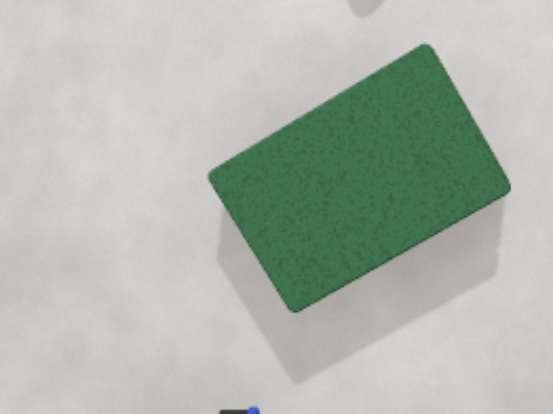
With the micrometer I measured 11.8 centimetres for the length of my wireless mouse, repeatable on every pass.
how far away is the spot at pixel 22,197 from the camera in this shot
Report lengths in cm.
35.3 centimetres
